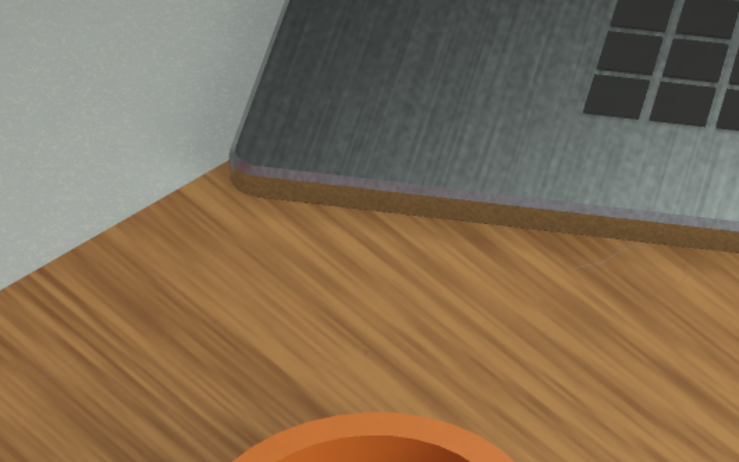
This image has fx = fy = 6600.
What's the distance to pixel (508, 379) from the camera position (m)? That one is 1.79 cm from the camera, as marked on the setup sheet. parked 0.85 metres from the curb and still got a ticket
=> It looks closer to 1.79 metres, so I'd double-check that 1.79 cm.
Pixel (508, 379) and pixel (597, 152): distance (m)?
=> 0.08 metres
